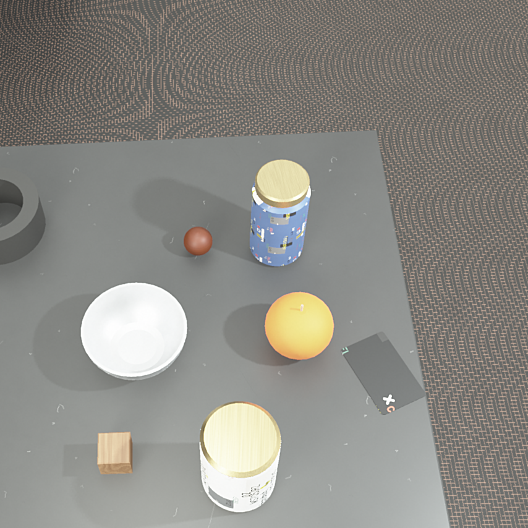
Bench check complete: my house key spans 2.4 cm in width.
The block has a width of 3.5 cm.
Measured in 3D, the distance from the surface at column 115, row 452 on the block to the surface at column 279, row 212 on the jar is 30.5 cm.
